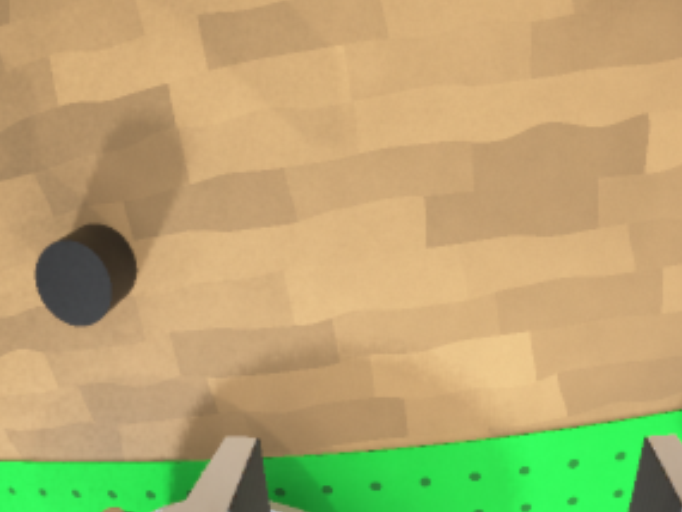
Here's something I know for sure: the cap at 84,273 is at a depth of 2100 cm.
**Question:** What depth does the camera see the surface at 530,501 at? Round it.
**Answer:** 21 cm

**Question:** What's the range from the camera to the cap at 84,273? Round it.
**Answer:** About 18 cm, going by the photo. Is 2100 cm a typo?

